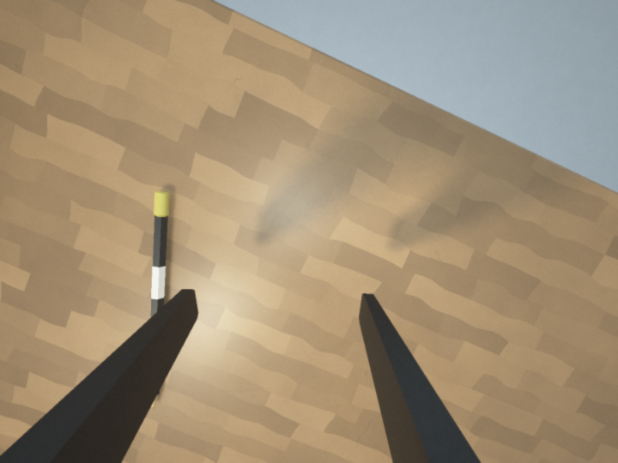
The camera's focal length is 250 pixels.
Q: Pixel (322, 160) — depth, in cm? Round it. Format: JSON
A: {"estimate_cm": 14}
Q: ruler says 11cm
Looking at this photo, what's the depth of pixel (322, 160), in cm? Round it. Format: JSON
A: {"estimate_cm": 11}
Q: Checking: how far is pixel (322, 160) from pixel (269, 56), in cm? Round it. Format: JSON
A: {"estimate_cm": 5}
